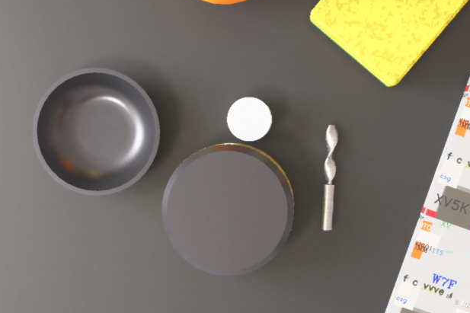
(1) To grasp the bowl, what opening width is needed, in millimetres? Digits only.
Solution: 82
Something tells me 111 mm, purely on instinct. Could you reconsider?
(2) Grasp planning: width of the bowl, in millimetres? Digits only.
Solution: 82
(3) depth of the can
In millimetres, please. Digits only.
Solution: 495
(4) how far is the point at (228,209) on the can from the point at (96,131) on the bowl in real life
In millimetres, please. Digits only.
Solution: 108
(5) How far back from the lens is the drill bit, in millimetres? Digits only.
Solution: 522
